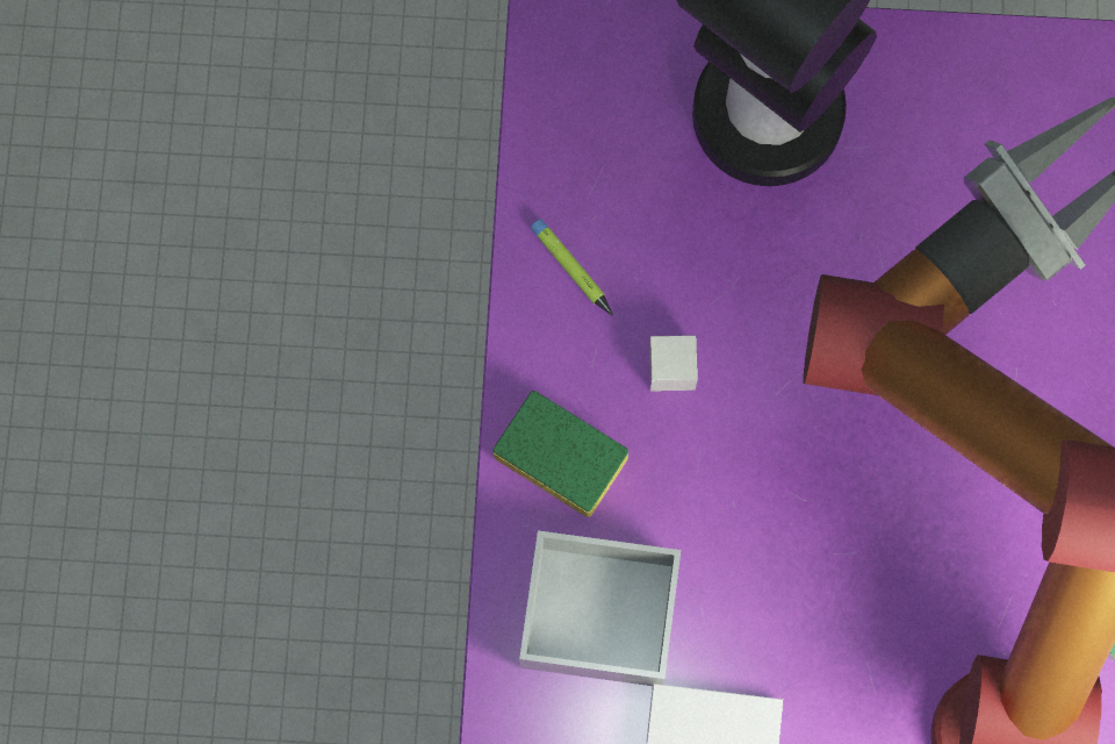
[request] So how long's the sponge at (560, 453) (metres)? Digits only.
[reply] 0.1
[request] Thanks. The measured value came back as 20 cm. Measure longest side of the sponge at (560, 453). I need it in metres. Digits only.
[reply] 0.2
